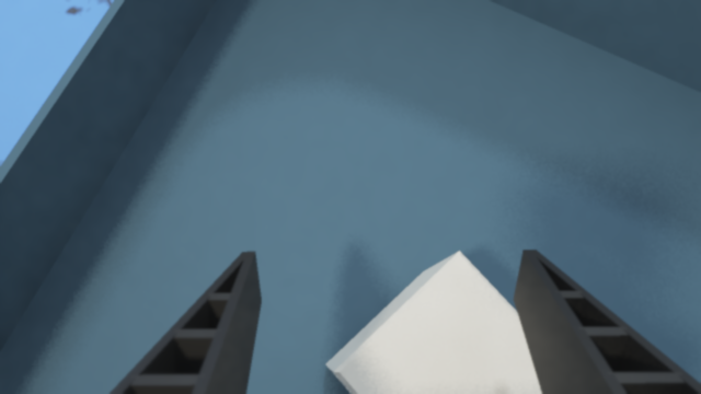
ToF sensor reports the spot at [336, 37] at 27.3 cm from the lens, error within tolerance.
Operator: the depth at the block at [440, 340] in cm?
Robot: 17.7 cm.
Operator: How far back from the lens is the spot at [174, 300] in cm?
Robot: That's 23.1 cm.
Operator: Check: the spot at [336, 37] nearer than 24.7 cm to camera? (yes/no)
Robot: no
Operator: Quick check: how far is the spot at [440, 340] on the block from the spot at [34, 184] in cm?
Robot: Straight line: 15.7 cm.
